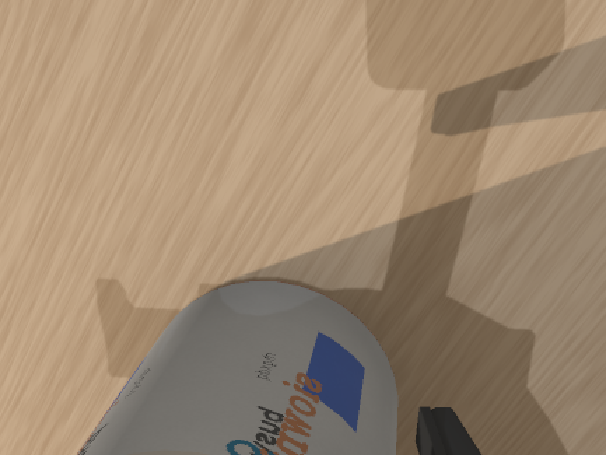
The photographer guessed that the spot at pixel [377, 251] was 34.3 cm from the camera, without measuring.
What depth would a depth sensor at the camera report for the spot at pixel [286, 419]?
Close to 16.8 cm.
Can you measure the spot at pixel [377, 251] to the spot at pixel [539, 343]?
Just about 5.1 cm.
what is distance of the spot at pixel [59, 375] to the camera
Looks like 25.9 cm.
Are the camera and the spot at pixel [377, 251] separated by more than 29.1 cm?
no
